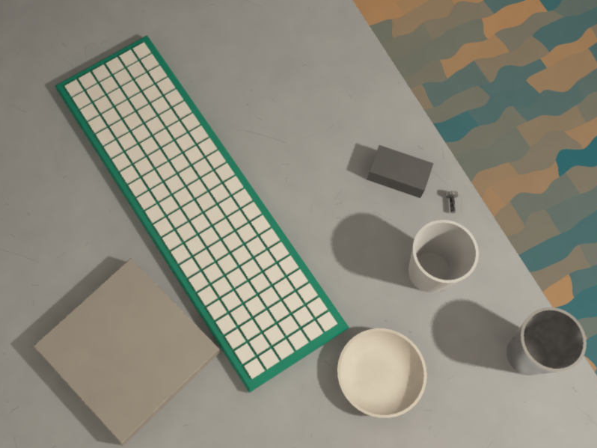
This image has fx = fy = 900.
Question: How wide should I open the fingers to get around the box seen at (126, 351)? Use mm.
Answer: 141

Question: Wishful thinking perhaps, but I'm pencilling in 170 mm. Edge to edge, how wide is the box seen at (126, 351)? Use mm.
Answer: 141

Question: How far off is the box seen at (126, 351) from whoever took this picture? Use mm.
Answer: 961

